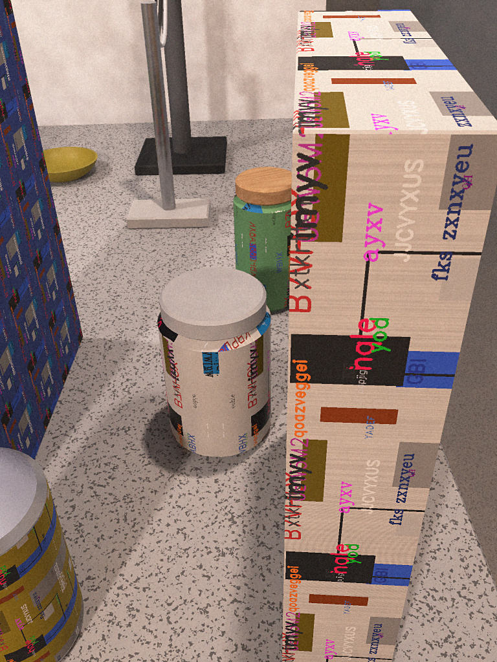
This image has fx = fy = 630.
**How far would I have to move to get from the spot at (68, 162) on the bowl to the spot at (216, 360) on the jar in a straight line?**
64 cm.

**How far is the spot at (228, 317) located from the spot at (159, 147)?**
39.8 cm.

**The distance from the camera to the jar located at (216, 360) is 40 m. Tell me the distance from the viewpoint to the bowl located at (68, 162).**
93 cm.

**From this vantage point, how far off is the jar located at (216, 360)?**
It looks closer to 40.1 cm, so I'd double-check that 40 m.

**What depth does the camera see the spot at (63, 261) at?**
52.9 cm.

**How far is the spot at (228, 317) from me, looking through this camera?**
39.3 cm.

